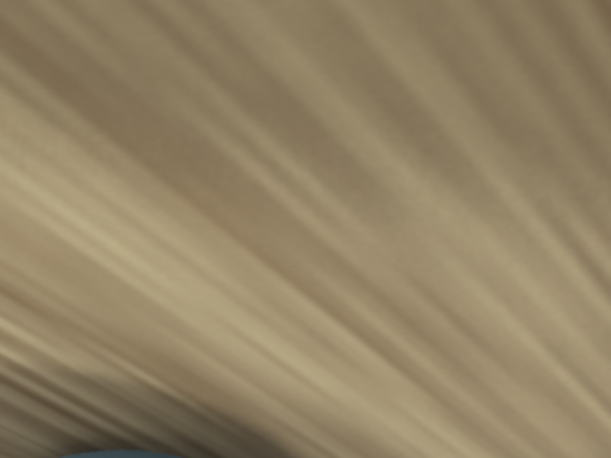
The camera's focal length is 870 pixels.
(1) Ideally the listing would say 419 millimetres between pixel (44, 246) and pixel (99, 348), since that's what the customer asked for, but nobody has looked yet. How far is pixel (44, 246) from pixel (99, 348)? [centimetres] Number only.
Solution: 2.5
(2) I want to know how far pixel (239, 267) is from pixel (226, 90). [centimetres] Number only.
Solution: 2.9
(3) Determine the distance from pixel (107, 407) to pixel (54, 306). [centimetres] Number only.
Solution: 3.1
